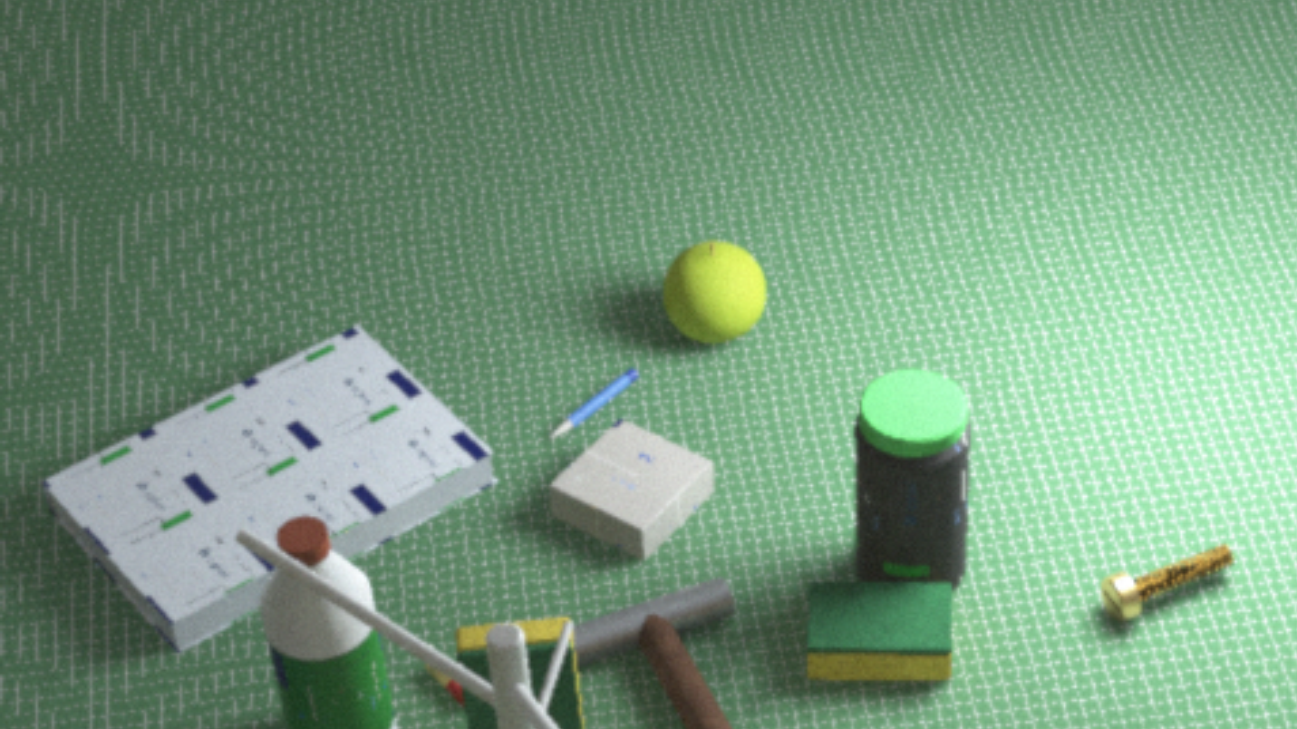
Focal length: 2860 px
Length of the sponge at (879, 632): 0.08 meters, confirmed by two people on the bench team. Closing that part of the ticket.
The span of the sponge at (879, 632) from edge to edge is 0.06 meters.
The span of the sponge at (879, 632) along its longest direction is 0.08 meters.
